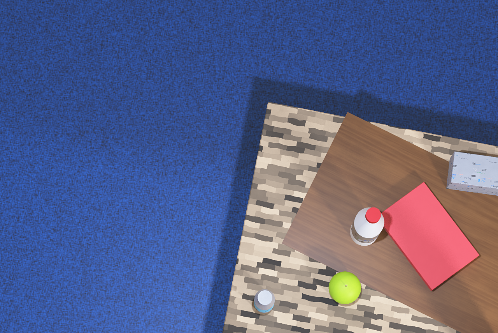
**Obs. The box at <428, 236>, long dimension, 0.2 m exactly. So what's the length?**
0.2 m

